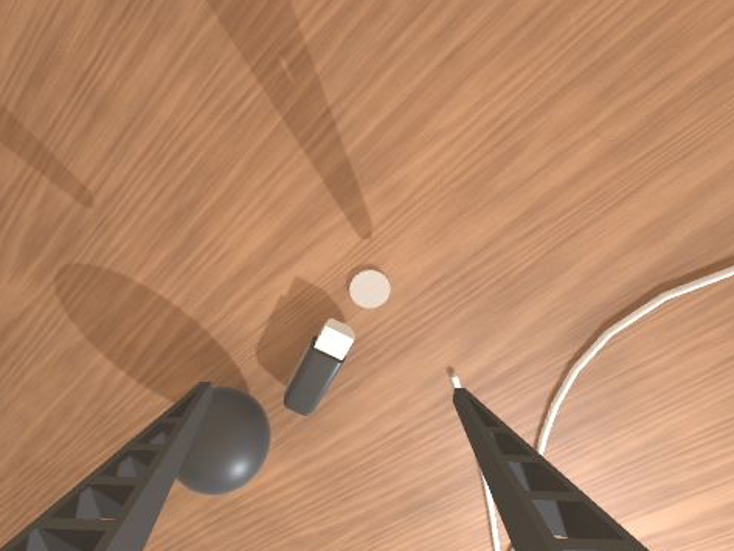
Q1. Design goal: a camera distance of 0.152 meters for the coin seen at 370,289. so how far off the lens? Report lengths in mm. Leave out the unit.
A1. 185

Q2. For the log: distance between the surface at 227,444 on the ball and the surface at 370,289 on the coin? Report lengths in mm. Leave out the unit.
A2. 104

